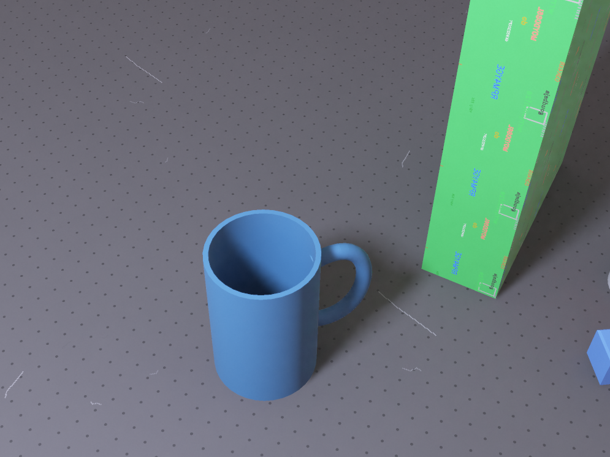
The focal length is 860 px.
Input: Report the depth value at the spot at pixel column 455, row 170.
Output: roughly 52.4 cm
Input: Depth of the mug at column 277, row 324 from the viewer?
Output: roughly 47.3 cm
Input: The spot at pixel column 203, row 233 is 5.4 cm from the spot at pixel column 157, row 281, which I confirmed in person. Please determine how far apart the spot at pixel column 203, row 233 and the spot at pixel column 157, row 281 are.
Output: 5.4 cm
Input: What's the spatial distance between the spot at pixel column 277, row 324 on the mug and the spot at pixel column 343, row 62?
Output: roughly 36 cm
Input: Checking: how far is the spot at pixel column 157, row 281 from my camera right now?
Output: roughly 60.5 cm
